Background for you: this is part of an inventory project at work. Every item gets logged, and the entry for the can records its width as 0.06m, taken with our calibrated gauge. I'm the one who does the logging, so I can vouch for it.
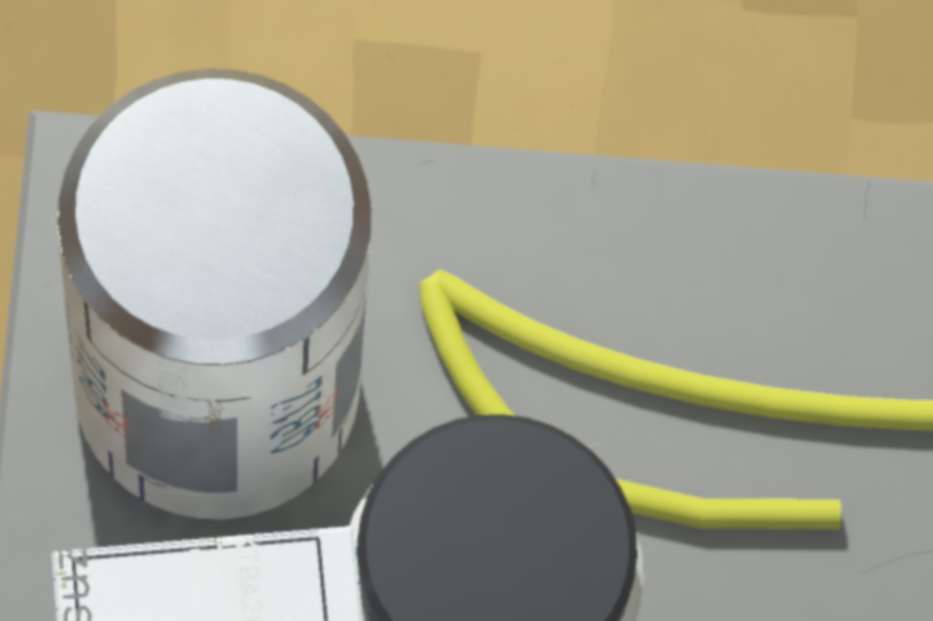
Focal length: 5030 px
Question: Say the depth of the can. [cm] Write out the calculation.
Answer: Actual size ≈ 6.0 cm (given)
Edges: (64, 294), (365, 294)
Apparent size = 365 - 64 = 301 px
Distance from the camera = focal length * actual size / apparent size = 5030 * 6.0 / 301 = 100.3 cm
